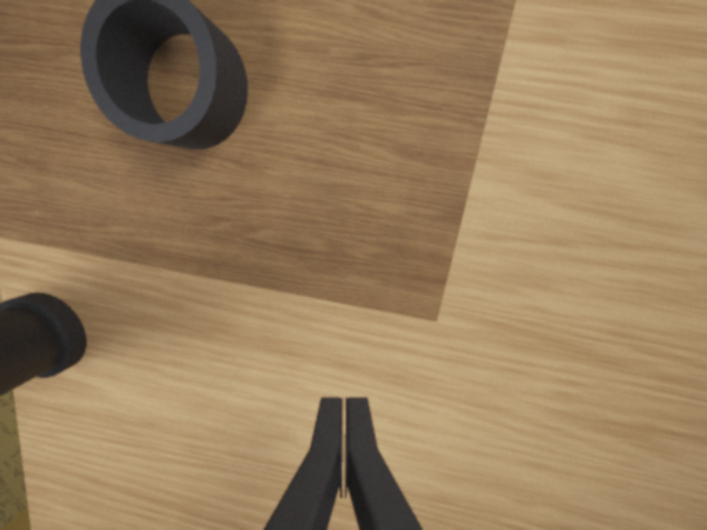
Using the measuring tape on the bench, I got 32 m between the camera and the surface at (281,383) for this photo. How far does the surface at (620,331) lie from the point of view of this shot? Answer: Around 26.8 cm.
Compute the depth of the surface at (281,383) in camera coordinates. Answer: Roughly 32 cm. The 32 m figure must have the wrong number or unit.
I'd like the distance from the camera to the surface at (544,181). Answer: Around 24.7 cm.
